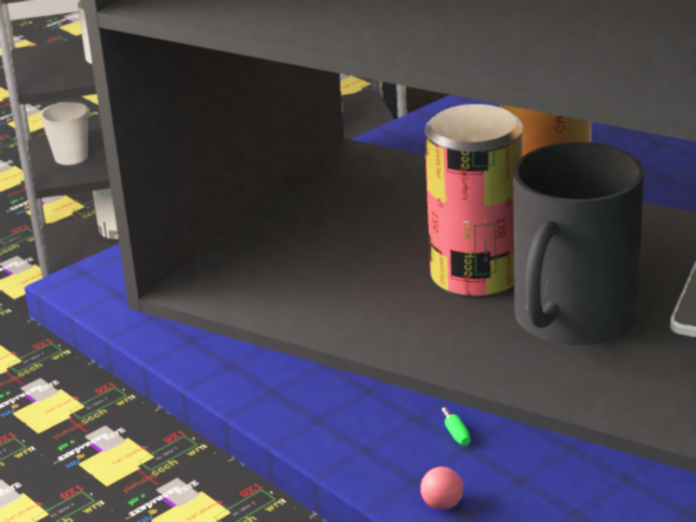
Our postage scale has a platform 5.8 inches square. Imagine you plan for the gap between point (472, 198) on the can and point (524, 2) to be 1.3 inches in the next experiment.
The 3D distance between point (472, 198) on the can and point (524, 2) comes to 5.6 inches.
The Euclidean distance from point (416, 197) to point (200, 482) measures 35.4 inches.
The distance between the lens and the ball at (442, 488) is 37.8 inches.
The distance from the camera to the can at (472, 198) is 43.8 inches.
